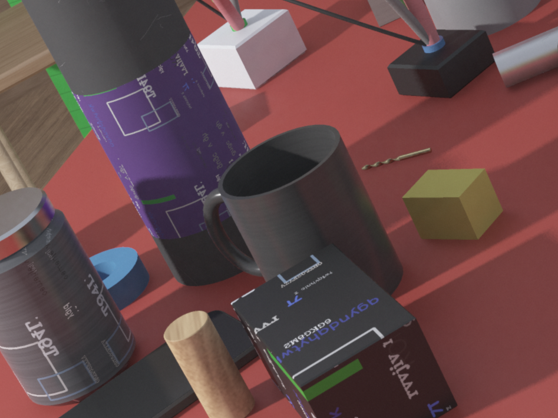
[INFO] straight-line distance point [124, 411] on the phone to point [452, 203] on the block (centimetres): 23.6
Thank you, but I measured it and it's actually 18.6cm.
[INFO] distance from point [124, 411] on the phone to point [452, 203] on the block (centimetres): 18.6
